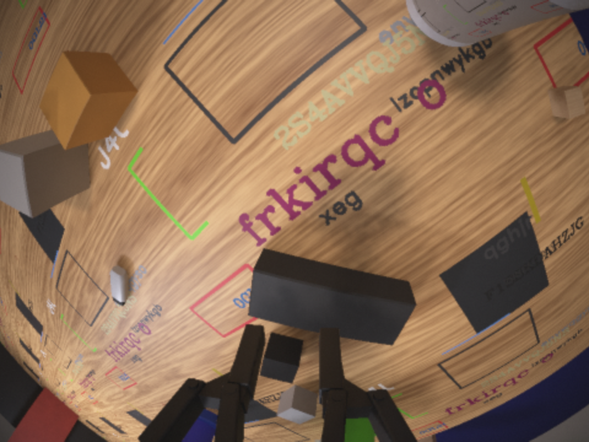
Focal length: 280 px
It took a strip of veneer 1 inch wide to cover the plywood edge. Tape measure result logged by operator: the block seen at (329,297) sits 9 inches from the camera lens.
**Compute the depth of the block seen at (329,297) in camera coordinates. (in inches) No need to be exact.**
9 inches.

